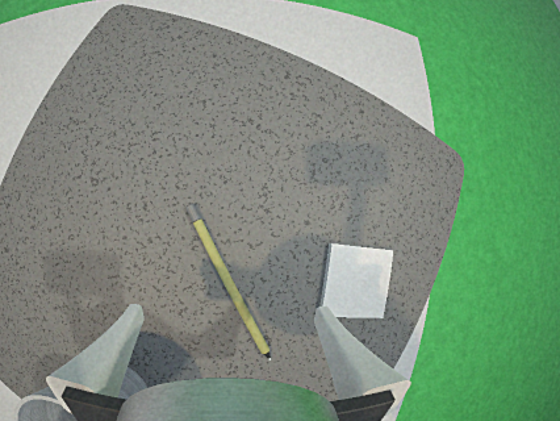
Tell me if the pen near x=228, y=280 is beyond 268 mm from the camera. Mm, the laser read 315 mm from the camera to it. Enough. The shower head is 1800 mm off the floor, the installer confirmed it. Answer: yes
